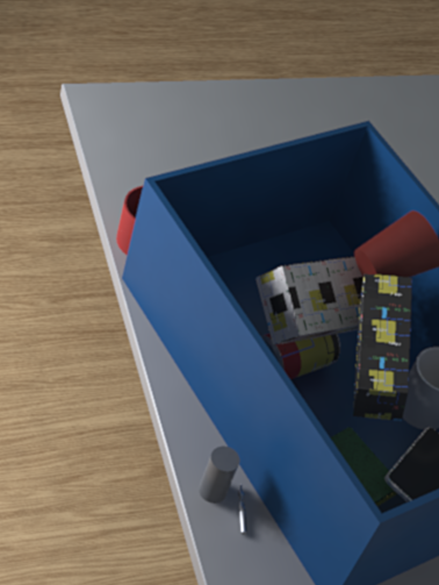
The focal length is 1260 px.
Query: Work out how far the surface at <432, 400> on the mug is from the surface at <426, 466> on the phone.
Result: ~0.1 metres
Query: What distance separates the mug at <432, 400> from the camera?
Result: ~1.83 metres
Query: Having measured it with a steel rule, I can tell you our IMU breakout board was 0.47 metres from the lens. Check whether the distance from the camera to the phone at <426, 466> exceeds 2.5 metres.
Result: no
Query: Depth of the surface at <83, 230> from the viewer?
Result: ~3.1 metres
